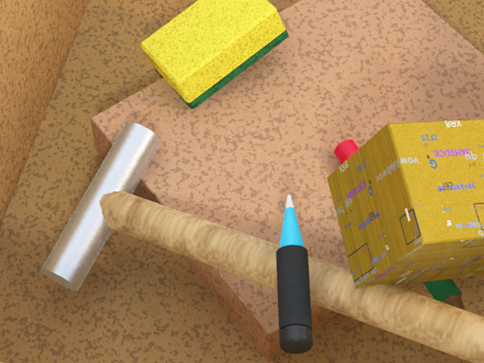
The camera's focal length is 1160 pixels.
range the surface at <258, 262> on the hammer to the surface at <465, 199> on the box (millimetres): 132
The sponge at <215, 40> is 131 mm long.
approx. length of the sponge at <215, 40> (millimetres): 131
